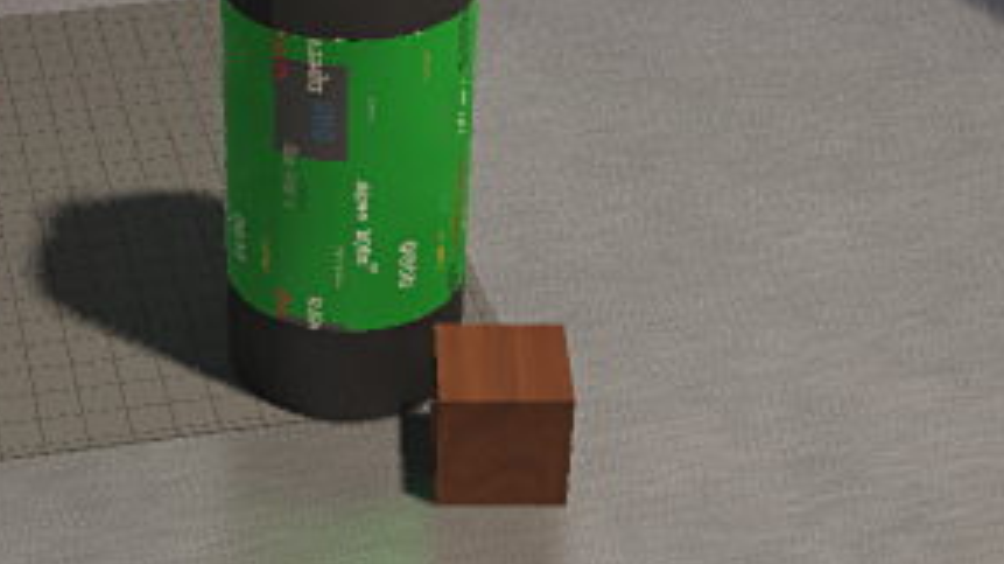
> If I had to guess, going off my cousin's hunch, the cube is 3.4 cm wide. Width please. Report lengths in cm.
4.7
